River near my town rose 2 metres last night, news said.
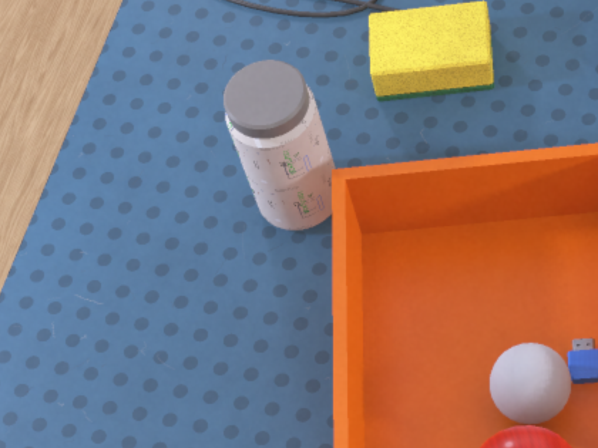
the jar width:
0.061 metres
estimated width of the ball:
0.053 metres
